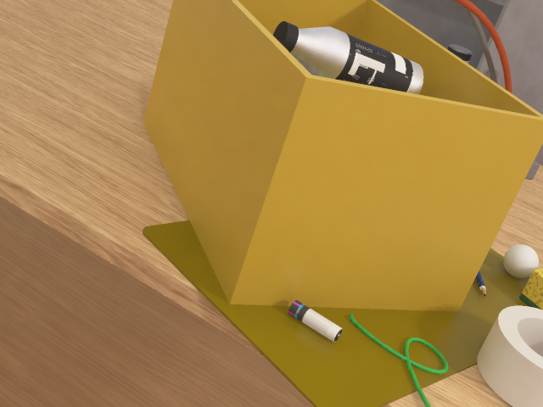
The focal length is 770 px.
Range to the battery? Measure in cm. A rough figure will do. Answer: 69 centimeters from the camera.
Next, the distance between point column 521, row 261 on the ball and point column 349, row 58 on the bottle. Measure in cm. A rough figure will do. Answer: Close to 32 centimeters.
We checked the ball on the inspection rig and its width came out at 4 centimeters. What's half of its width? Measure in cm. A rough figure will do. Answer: That would be 2 centimeters.
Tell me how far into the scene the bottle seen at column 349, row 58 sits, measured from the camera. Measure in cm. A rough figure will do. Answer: It's 84 centimeters away.
